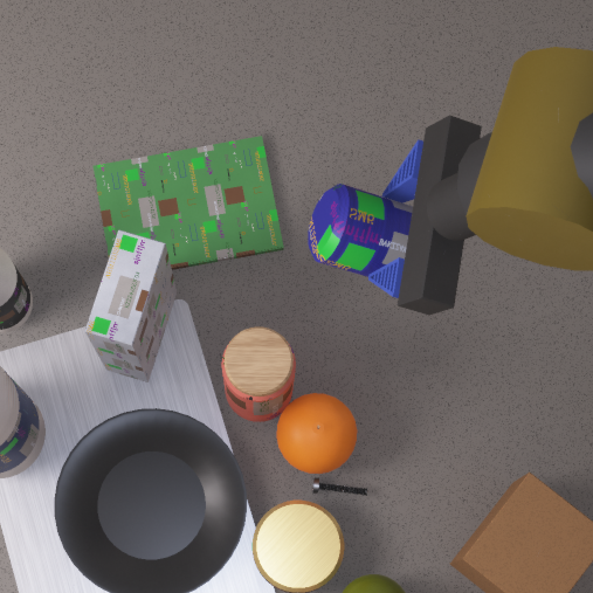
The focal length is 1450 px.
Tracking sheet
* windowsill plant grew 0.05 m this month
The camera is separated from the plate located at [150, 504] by 1.36 m.
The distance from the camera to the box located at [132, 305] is 1.22 m.
